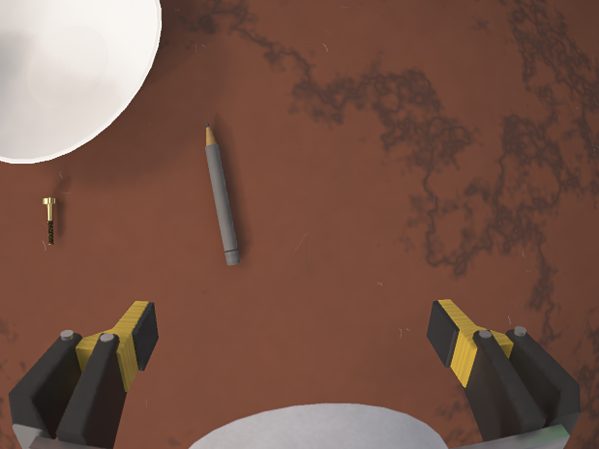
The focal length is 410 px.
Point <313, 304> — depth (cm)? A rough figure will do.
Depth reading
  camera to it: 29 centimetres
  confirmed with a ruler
29 centimetres
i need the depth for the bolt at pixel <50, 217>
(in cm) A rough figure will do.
about 26 centimetres
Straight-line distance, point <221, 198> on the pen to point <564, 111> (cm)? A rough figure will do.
about 33 centimetres
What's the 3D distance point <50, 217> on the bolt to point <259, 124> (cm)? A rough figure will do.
about 17 centimetres
